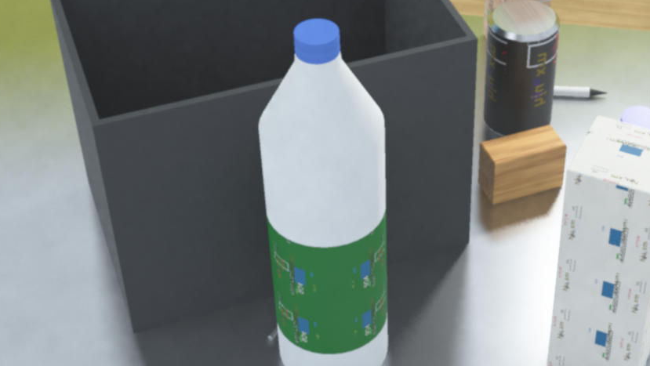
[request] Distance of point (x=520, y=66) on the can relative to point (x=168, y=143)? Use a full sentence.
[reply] A straight line from point (x=520, y=66) on the can to point (x=168, y=143) would be 37.5 cm long.
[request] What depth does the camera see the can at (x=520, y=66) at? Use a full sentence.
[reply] The depth at the can at (x=520, y=66) is 120.9 cm.
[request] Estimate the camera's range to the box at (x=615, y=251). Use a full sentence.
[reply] Along the camera's viewing axis, the box at (x=615, y=251) is 94.3 cm out.
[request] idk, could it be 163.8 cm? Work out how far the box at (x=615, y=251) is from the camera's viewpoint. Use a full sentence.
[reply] Seen from the camera, the box at (x=615, y=251) lies at a depth of 94.3 cm.
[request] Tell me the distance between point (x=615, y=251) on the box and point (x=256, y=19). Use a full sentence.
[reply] A straight line from point (x=615, y=251) on the box to point (x=256, y=19) would be 41 cm long.
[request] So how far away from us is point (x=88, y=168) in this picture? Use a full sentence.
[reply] Seen from the camera, point (x=88, y=168) lies at a depth of 116.7 cm.
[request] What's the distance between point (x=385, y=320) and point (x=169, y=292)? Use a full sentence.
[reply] The straight-line distance between point (x=385, y=320) and point (x=169, y=292) is 18 cm.
